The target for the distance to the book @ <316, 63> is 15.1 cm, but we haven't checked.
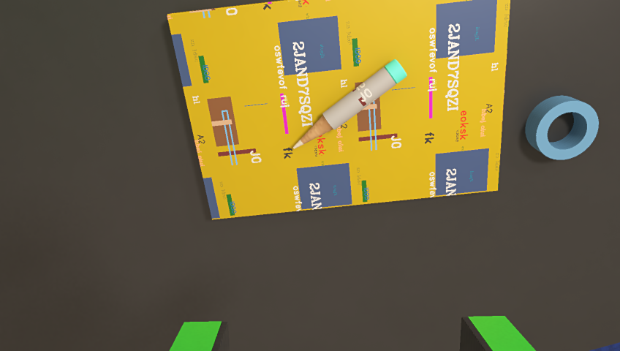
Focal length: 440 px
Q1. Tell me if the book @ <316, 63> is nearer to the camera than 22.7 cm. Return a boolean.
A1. false

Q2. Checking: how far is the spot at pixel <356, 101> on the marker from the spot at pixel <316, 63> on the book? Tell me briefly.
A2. approx 4.2 cm

